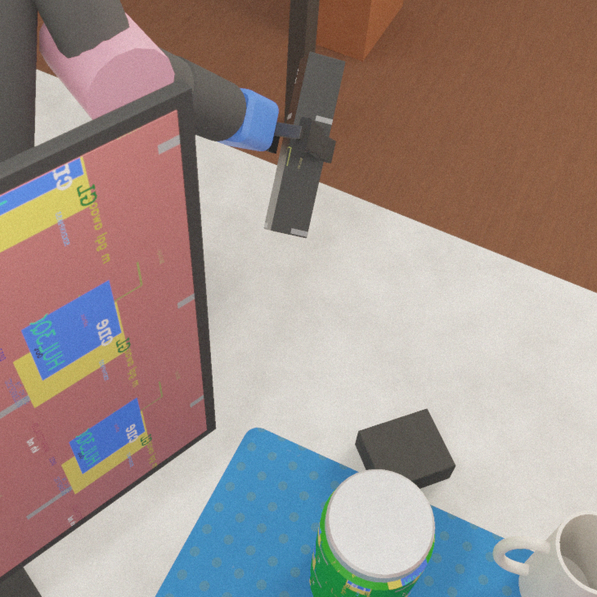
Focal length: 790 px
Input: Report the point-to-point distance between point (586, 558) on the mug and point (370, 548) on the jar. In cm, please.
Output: 24.5
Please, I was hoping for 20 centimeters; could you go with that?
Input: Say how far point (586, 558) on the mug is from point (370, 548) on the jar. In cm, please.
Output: 24.5
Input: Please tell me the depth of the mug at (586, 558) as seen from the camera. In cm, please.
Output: 70
